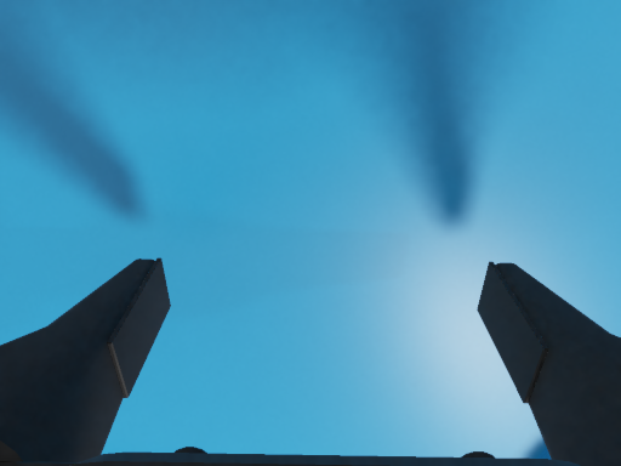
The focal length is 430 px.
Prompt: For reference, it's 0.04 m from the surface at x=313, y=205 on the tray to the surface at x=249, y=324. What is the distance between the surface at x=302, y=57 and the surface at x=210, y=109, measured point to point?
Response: Straight-line distance, the surface at x=302, y=57 to the surface at x=210, y=109: 0.02 m.

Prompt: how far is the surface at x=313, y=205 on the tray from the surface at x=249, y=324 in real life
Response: The straight-line distance between the surface at x=313, y=205 on the tray and the surface at x=249, y=324 is 0.04 m.

